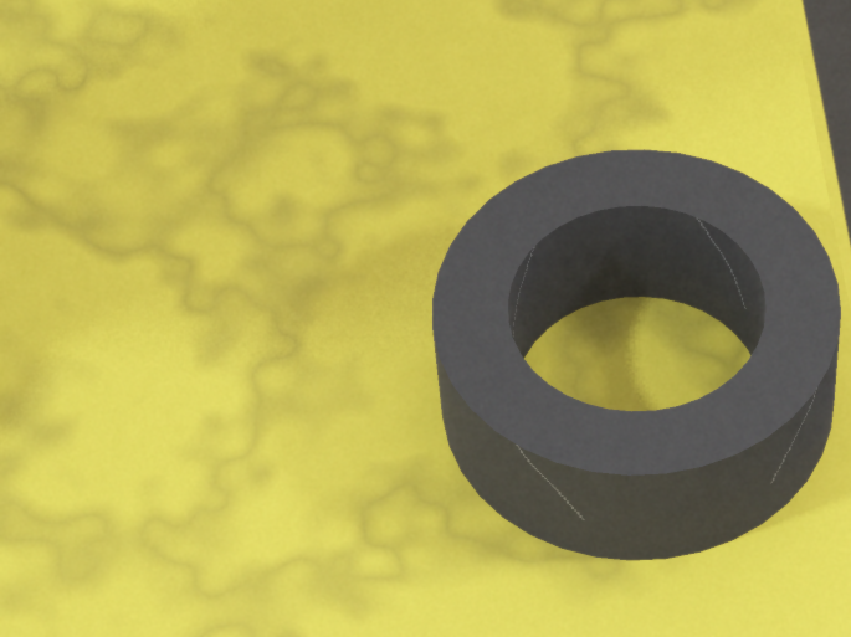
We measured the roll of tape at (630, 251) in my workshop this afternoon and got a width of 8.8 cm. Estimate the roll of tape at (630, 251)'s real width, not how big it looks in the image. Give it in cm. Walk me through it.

Real size ≈ 8.8 cm (your figure)
There's nothing to calculate: the width is 8.8 cm.
